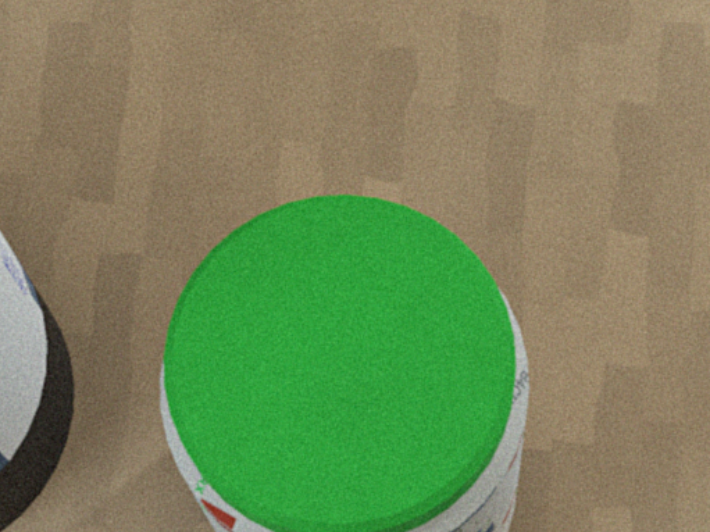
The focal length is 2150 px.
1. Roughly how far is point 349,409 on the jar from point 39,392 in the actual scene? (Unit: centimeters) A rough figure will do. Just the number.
12
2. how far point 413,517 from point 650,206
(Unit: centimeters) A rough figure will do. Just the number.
17
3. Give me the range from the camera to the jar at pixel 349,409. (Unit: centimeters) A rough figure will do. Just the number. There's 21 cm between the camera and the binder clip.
43
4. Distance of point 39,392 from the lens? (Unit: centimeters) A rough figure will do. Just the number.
52
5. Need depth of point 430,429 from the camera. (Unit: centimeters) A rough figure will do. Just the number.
43
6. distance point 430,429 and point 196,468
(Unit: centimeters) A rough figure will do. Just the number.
5
